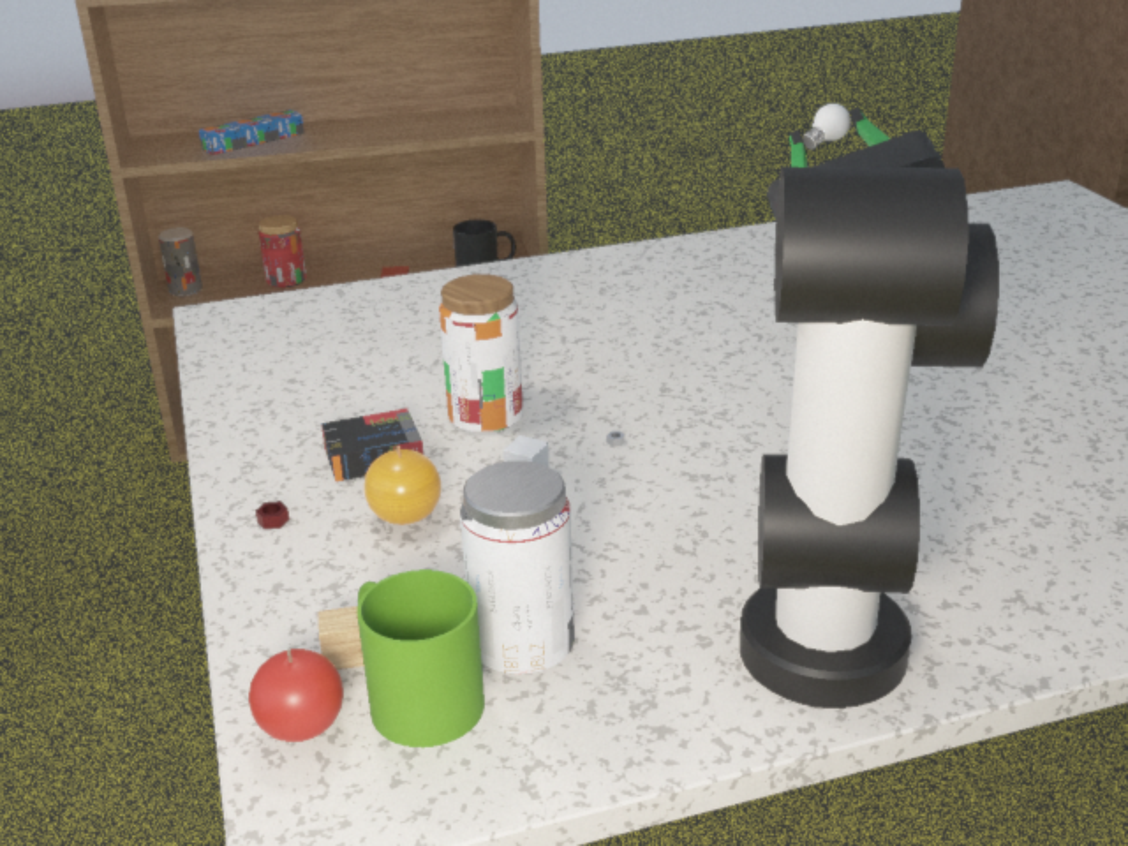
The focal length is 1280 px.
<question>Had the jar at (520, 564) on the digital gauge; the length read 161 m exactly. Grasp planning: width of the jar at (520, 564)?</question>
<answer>78 mm.</answer>
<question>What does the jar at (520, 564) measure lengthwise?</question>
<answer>About 161 mm, going by the photo. Is 161 m a typo?</answer>
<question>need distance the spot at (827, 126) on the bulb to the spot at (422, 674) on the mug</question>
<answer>562 mm.</answer>
